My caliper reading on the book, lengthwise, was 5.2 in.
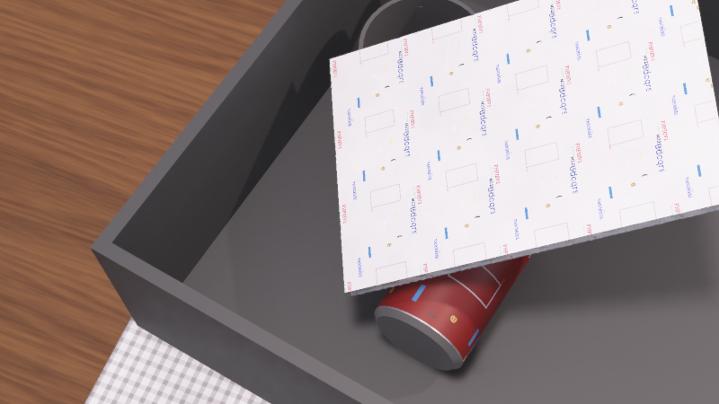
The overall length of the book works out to 5.2 in.
